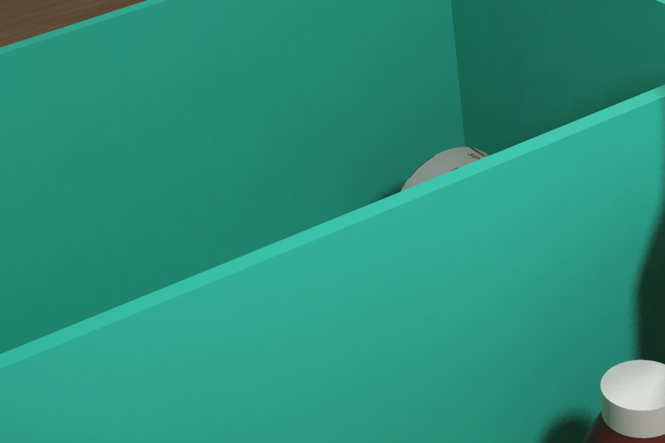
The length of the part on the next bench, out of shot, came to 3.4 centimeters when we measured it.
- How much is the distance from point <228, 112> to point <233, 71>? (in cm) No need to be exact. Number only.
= 2
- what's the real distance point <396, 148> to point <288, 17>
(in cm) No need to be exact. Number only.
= 12
